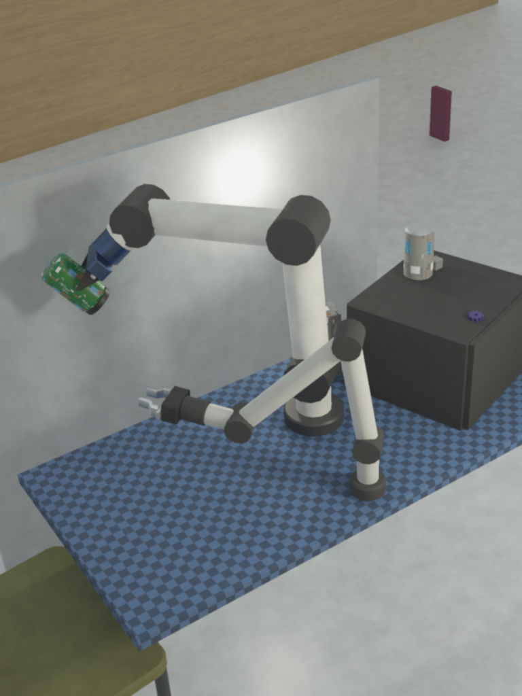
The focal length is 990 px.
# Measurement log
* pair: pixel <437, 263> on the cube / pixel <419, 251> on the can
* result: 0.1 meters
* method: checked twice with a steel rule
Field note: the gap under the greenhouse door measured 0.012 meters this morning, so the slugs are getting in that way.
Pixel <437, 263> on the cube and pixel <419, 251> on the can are 0.1 meters apart.
